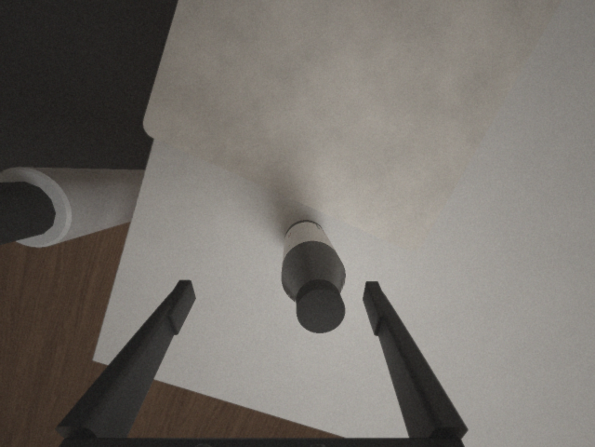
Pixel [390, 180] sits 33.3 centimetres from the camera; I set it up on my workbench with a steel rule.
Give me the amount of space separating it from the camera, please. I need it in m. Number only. 0.333
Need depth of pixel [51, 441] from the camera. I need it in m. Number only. 1.504
